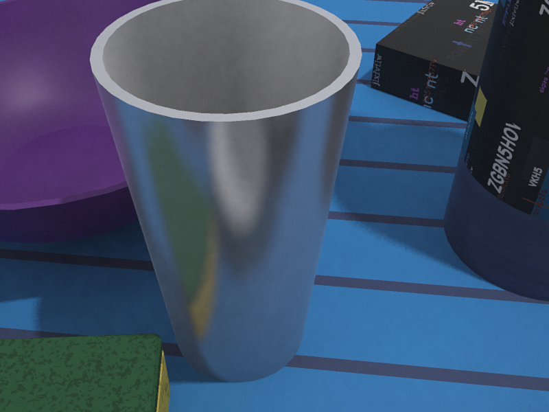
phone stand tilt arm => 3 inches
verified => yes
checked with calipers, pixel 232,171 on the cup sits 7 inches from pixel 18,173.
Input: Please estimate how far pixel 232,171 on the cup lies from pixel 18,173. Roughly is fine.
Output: I'll go with the given 7 inches.
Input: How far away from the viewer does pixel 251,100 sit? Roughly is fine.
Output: 7 inches.
